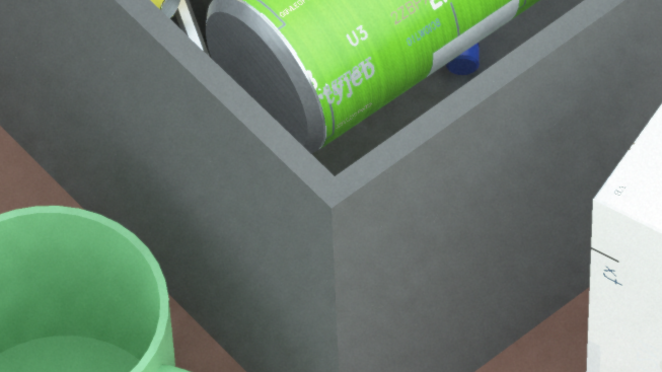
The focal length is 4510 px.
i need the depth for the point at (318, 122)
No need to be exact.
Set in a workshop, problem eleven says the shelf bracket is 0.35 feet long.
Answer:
about 5 feet
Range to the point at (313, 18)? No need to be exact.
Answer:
about 5 feet
